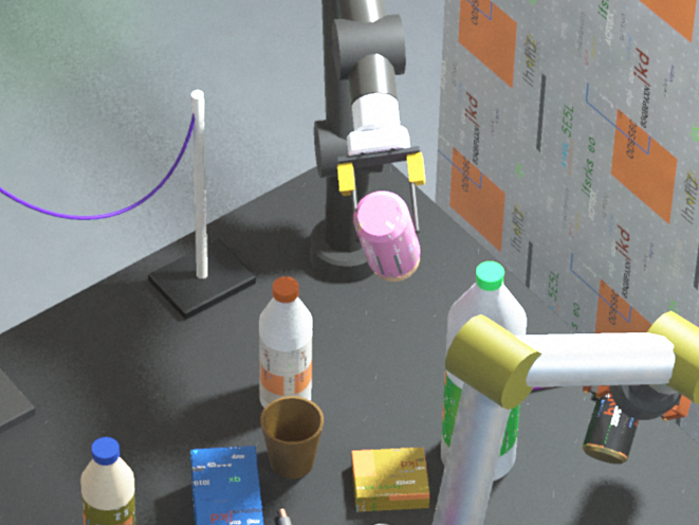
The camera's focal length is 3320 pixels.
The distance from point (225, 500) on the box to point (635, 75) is 0.7 metres.
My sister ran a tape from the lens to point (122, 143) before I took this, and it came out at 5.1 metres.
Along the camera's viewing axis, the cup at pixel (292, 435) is 3.9 metres out.
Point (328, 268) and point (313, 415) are 0.3 metres apart.
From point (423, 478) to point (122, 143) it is 1.4 metres.
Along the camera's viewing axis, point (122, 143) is 5.1 metres out.
